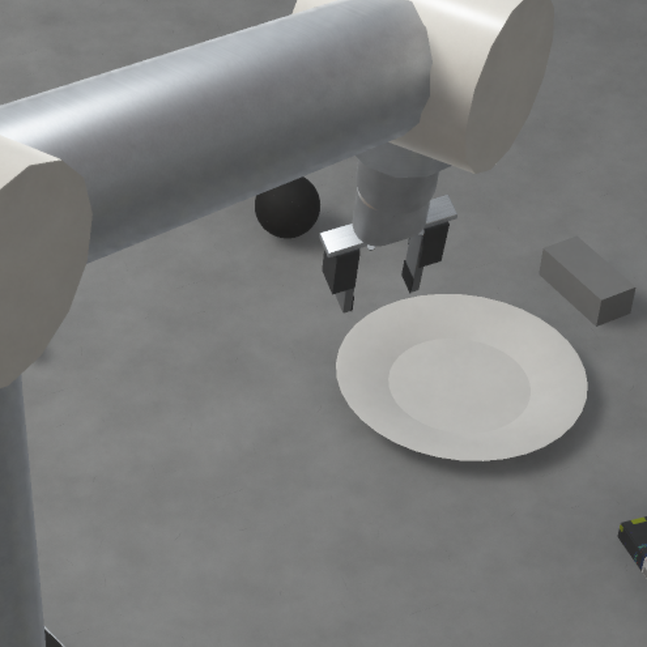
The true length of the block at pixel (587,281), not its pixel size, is 0.3 feet.
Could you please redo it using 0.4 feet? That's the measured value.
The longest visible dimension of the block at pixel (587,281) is 0.4 feet.
